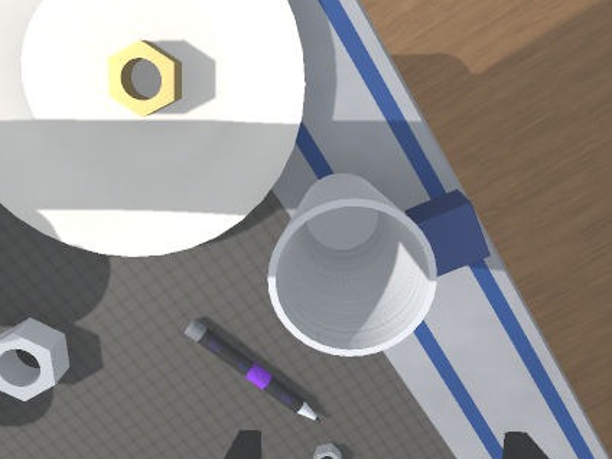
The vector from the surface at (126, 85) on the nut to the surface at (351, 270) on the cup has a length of 149 millimeters.
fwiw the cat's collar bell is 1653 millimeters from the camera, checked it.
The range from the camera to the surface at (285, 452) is 366 millimeters.
